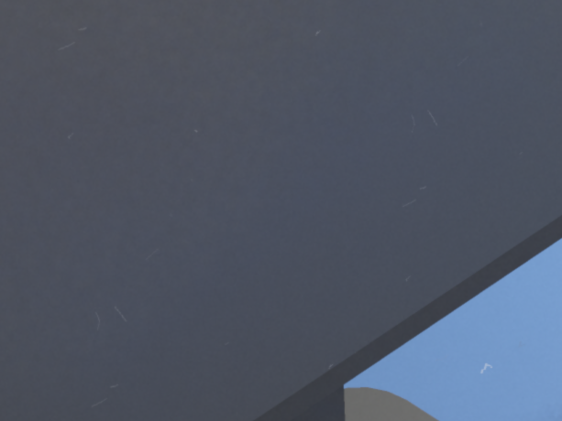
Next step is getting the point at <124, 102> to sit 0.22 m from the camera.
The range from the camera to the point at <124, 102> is 1.05 m.
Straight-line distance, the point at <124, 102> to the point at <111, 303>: 0.07 m.
